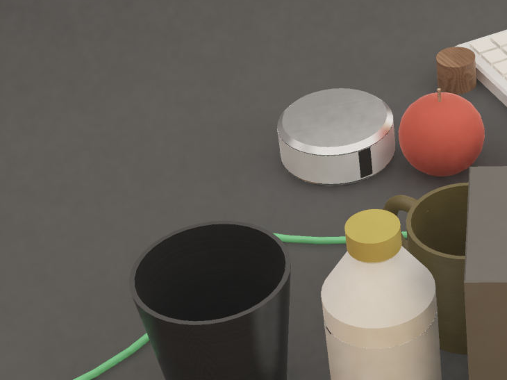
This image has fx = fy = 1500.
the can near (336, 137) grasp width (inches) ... 3.3
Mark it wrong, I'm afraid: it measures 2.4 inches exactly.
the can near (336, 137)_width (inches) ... 2.4
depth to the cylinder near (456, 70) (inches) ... 33.7
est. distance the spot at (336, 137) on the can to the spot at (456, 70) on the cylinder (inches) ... 3.9
